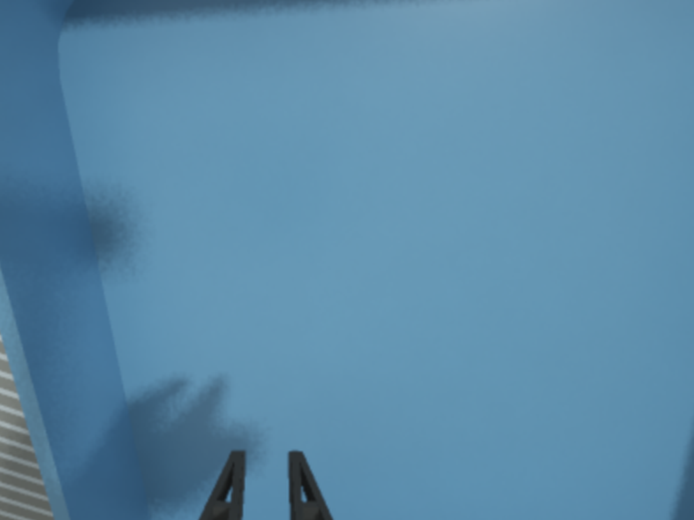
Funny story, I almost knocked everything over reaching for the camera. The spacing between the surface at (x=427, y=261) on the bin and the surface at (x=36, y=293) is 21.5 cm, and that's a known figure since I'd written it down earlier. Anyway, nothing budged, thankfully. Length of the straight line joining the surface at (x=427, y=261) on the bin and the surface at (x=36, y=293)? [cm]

21.5 cm.

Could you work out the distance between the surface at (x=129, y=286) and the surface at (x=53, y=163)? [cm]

8.9 cm.

